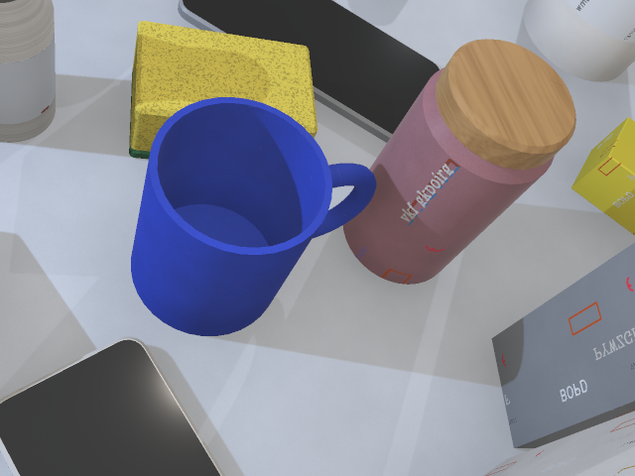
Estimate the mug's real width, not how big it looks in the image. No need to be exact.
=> 0.07 meters
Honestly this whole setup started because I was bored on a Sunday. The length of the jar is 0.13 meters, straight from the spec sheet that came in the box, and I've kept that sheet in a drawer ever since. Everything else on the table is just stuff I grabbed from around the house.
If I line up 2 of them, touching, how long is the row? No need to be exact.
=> 0.26 meters
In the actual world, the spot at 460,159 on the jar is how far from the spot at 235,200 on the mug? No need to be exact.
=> 0.12 meters
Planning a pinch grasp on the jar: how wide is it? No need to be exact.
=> 0.06 meters
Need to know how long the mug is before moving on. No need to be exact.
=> 0.11 meters
